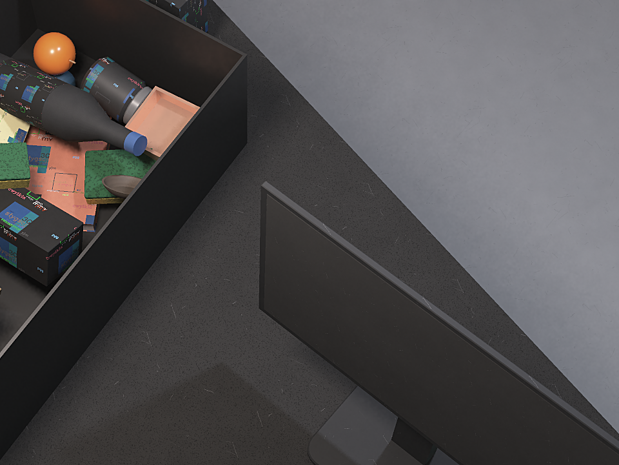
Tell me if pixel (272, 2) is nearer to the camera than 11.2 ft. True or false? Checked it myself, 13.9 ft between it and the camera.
false
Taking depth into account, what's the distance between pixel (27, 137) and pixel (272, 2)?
A straight line from pixel (27, 137) to pixel (272, 2) would be 6.4 ft long.
